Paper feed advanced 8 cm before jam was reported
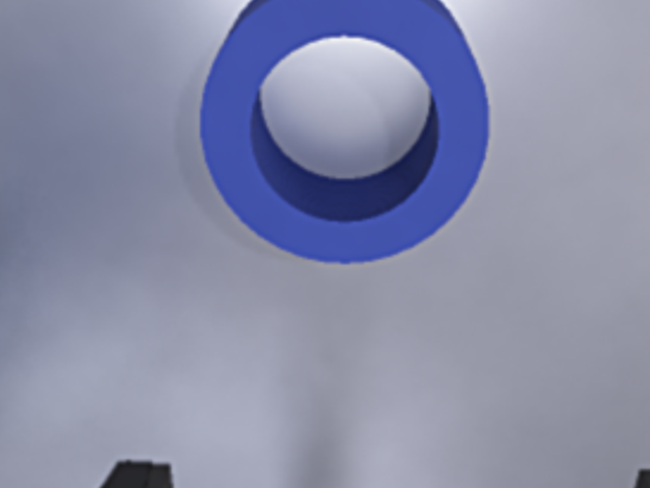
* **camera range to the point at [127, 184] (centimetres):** 40.4
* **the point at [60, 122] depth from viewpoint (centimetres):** 39.2
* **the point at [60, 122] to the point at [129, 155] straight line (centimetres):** 3.3
